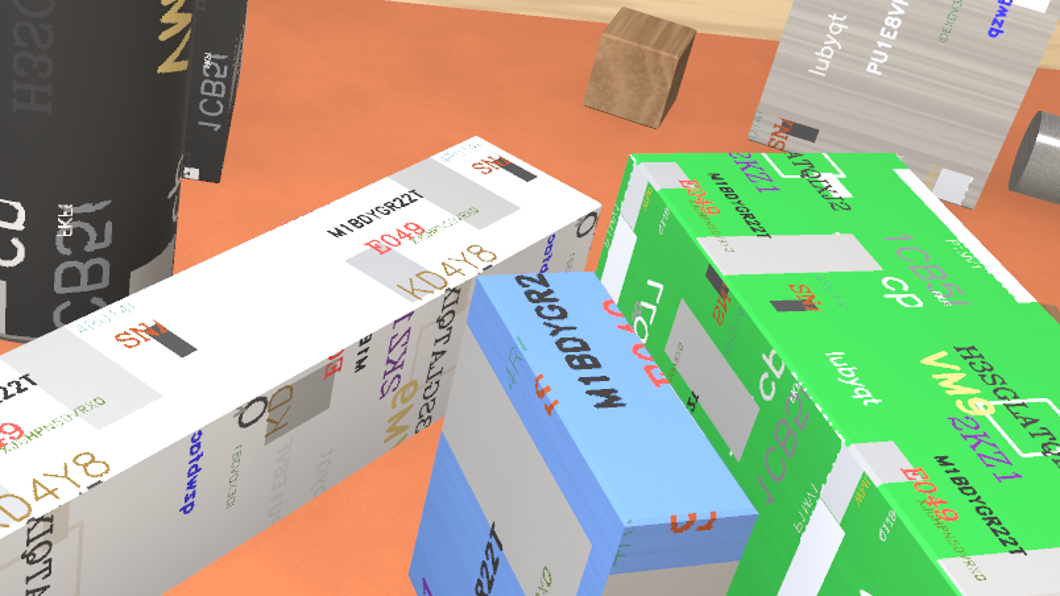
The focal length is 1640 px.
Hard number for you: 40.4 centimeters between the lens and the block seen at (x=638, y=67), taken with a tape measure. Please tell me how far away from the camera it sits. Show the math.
Depth ≈ 40.4 cm (given)
Answer: 40.4 cm
